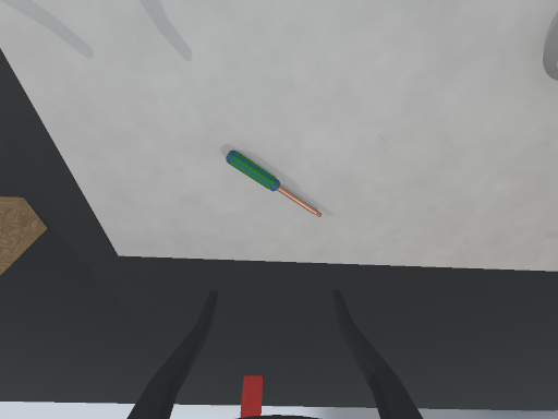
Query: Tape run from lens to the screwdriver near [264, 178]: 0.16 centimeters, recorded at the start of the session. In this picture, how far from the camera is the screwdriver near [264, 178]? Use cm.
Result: It looks closer to 31.4 centimeters, so I'd double-check that 0.16 centimeters.
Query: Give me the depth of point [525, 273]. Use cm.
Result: About 158.8 centimeters.
